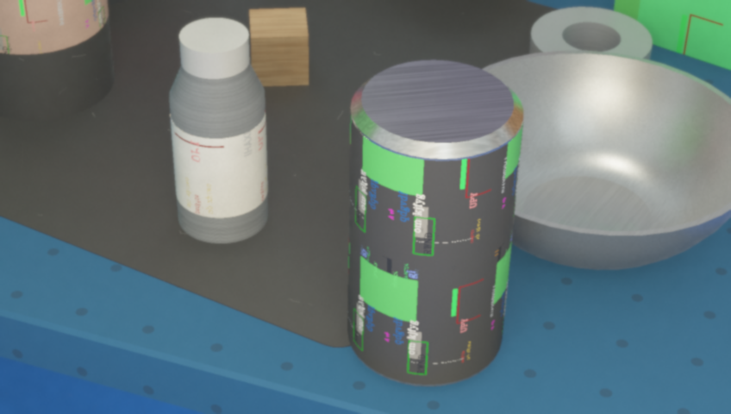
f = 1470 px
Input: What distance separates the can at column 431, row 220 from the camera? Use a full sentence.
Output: The distance from the camera to the can at column 431, row 220 is 552 millimeters.
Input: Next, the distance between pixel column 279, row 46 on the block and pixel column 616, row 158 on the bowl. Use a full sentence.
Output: The segment joining pixel column 279, row 46 on the block and pixel column 616, row 158 on the bowl has a length of 187 millimeters.
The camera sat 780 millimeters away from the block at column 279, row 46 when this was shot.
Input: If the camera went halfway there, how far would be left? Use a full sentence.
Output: That would be 390 millimeters.
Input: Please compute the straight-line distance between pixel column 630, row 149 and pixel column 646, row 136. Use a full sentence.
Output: Between pixel column 630, row 149 and pixel column 646, row 136, the distance is 10 millimeters.
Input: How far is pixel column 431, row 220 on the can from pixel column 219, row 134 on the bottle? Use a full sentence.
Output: Taking depth into account, pixel column 431, row 220 on the can and pixel column 219, row 134 on the bottle are 135 millimeters apart.
